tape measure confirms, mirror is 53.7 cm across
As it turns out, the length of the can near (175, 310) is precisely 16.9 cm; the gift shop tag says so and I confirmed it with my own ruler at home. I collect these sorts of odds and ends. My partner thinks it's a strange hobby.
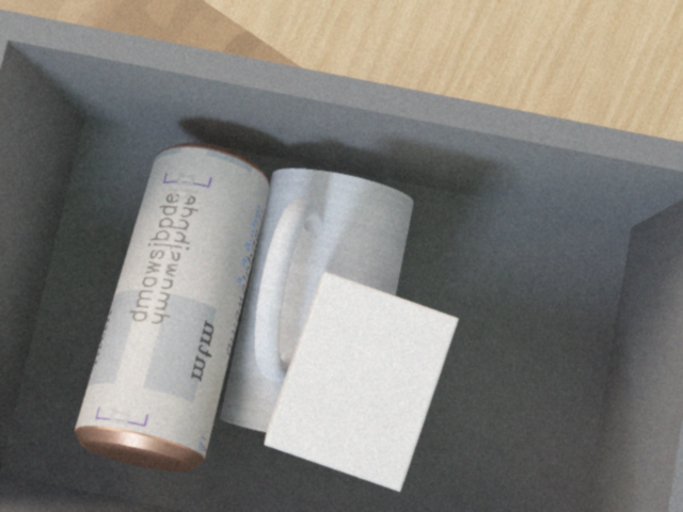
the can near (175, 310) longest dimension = 16.9 cm.
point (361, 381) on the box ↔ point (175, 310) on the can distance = 11.2 cm.
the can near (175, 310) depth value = 49.5 cm.
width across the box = 6.2 cm.
